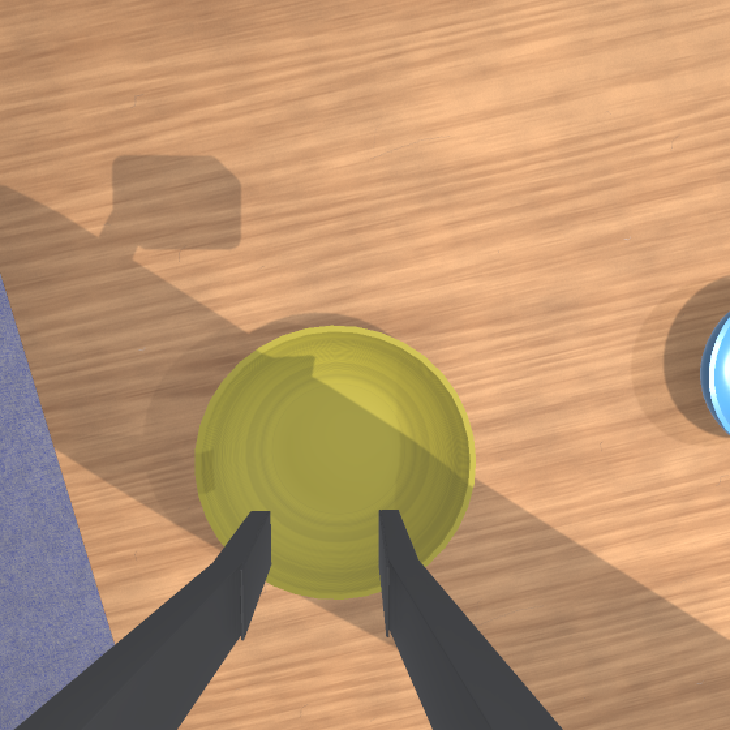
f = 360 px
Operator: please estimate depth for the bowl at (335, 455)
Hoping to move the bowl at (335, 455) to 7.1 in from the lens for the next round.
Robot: The depth is 8.3 in.
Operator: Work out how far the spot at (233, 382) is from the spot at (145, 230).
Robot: It's about 4.1 in.
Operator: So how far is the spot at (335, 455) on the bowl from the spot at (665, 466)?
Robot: I get 8 in.
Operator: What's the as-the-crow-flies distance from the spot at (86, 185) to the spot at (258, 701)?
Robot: Around 12.8 in.
